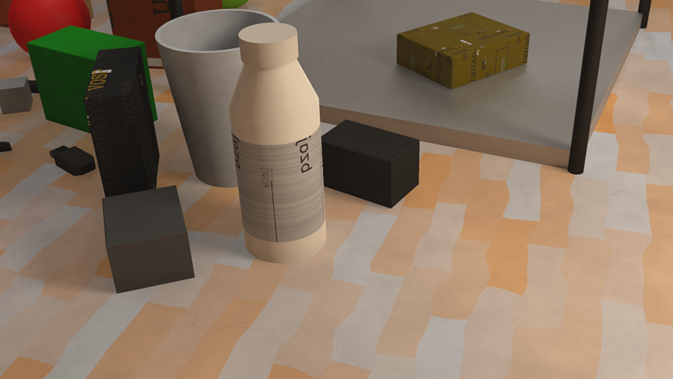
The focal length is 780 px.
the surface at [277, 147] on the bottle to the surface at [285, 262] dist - 7cm
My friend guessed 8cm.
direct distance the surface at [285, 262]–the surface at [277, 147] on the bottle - 7cm
